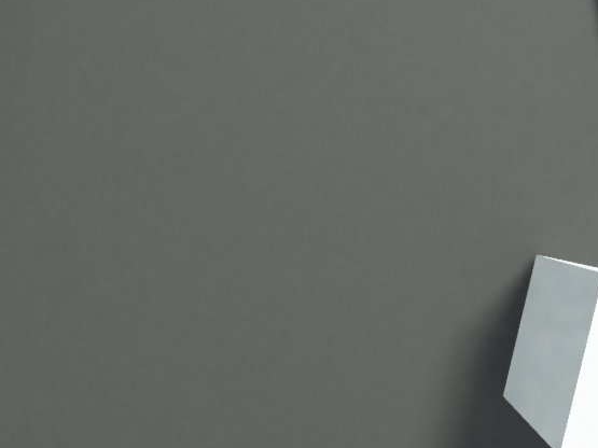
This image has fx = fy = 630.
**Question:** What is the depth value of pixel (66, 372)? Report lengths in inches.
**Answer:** roughly 7.5 in

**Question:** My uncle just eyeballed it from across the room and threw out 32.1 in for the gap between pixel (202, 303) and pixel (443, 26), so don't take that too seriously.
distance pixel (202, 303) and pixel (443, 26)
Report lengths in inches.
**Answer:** roughly 4.2 in

